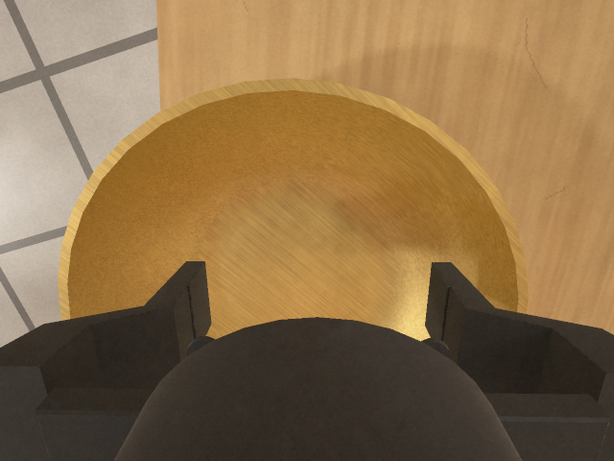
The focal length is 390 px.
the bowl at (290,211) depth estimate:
15 cm
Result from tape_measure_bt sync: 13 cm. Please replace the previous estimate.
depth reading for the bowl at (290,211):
13 cm
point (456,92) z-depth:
12 cm
